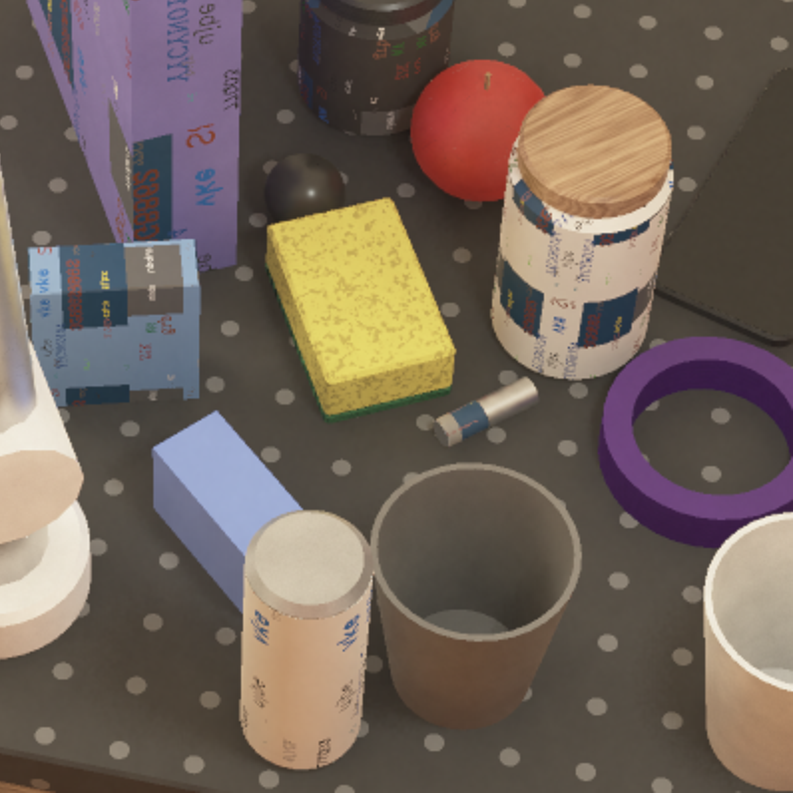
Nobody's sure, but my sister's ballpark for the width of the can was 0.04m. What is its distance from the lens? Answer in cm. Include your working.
Real size ≈ 5.1 cm
Opposite edges: (244, 637), (365, 641)
Size in the image = √((365 − 244)² + (641 − 637)²) = 121 px
Focal length ≈ 3540 px
Depth = focal length × real size ÷ size in the image = 3540 × 5.1 ÷ 121 = 149.2 cm
